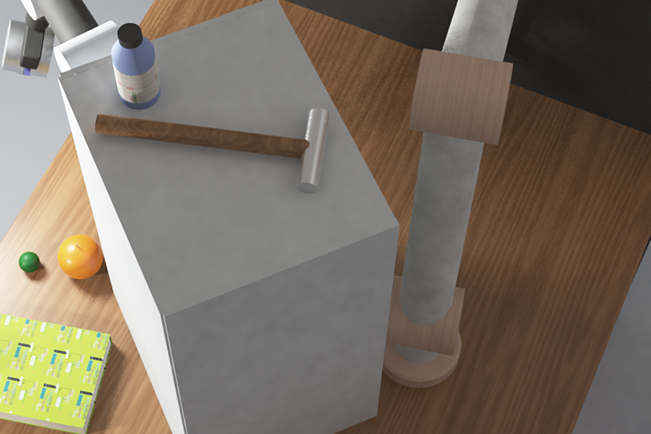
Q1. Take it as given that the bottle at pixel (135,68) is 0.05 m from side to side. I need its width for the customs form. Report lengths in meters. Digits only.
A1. 0.05

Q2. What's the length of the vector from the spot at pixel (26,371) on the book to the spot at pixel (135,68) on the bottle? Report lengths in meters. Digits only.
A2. 0.71

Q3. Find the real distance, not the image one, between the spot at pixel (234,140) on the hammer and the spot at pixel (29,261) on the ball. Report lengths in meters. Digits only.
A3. 0.72

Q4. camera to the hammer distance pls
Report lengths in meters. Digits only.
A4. 1.73

